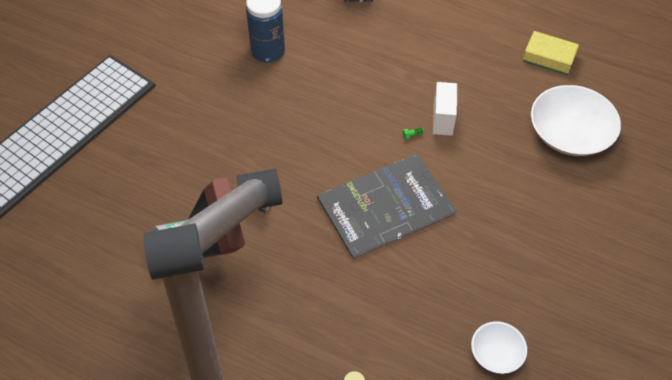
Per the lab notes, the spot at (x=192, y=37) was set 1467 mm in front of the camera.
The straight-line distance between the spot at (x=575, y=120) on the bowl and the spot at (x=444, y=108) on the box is 228 mm.
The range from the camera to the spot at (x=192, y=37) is 1467 mm.
